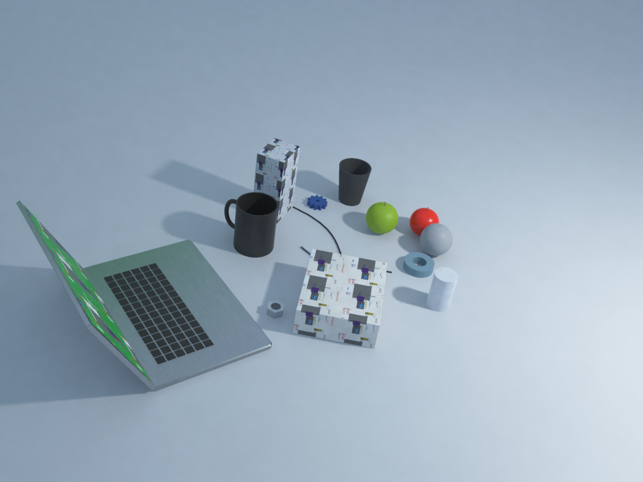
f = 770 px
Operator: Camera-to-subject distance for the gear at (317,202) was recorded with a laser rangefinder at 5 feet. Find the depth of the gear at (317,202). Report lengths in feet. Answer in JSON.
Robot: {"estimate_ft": 5}
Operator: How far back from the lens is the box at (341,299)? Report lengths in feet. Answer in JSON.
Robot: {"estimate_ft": 4}
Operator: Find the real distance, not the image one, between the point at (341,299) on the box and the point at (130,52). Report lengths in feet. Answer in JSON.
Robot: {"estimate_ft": 4}
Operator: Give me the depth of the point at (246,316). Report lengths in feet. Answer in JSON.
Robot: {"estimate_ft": 4}
